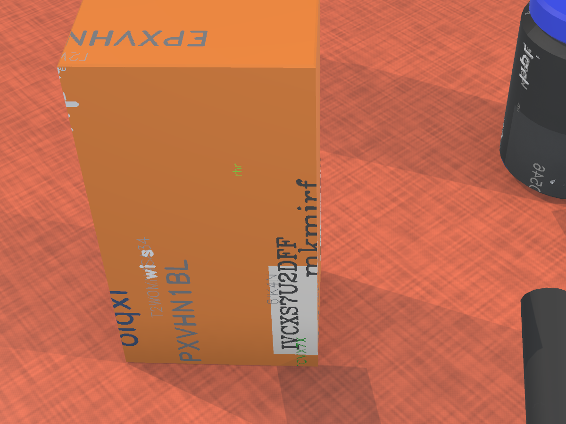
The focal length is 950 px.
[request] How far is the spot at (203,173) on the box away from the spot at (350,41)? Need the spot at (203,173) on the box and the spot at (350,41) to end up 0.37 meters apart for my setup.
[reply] 0.307 meters
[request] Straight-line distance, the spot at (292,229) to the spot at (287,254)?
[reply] 0.015 meters
